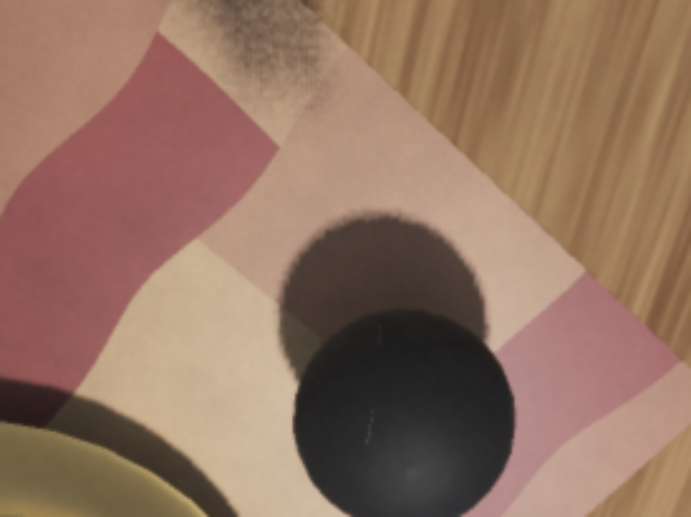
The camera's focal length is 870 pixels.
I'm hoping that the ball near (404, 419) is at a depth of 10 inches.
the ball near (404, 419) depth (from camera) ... 8 inches
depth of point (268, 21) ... 9 inches
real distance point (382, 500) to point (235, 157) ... 4 inches
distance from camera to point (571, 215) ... 9 inches
